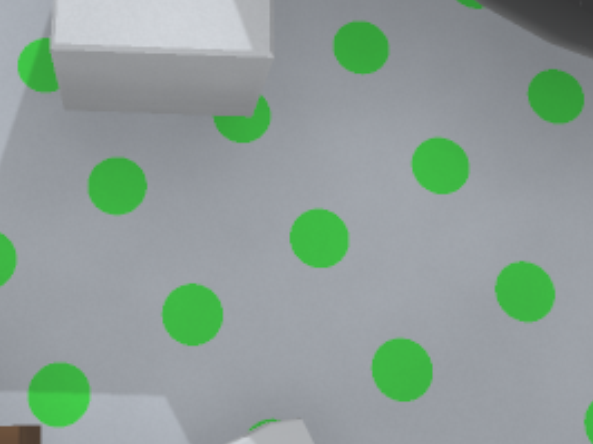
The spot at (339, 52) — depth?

0.242 m

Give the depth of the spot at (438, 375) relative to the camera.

0.231 m

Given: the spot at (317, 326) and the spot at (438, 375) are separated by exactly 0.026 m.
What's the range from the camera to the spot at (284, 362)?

0.218 m

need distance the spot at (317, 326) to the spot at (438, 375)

0.026 m

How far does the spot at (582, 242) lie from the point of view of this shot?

0.232 m

